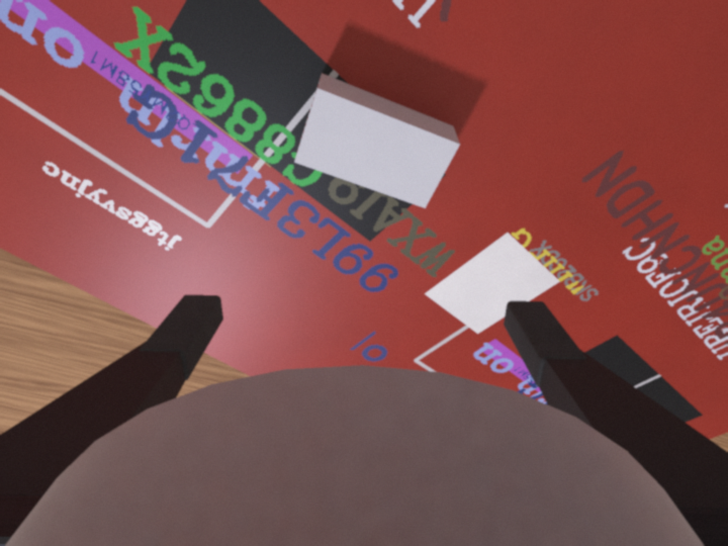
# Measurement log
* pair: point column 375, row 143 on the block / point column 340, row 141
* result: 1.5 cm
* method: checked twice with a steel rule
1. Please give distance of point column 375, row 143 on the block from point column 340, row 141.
1.5 cm
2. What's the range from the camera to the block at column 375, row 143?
19.3 cm
